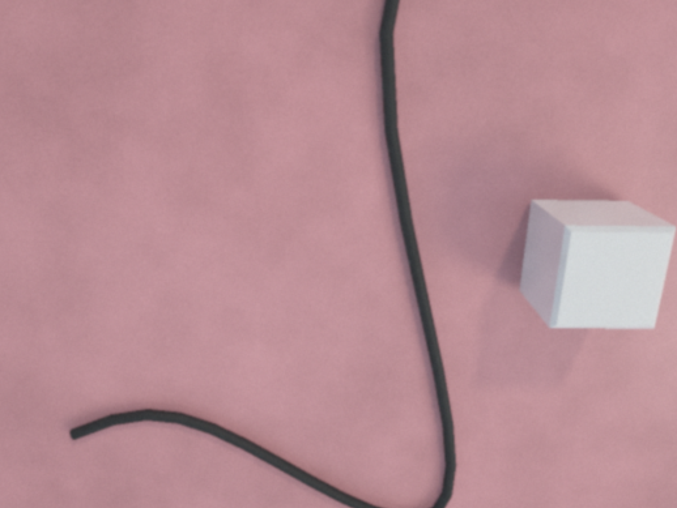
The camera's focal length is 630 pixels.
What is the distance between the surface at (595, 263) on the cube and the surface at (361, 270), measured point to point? 7.6 cm
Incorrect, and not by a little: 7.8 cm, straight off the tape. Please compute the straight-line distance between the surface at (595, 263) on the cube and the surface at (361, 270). 7.8 cm
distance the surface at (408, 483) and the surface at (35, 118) 19.6 cm
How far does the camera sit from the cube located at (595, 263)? 19.2 cm
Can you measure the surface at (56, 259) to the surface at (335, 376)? 10.9 cm
